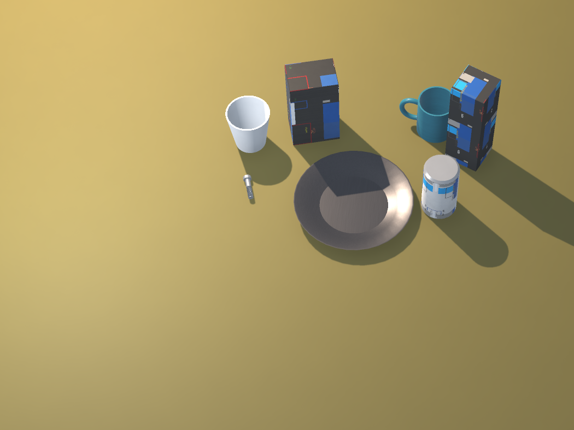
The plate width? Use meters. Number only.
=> 0.22
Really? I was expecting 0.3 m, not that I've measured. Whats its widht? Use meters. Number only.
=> 0.22
